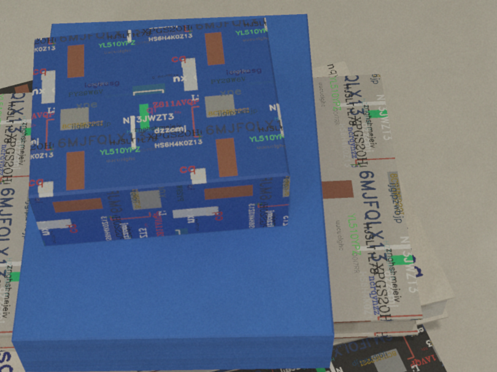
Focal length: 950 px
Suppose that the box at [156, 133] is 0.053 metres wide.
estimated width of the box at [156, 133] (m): 0.053
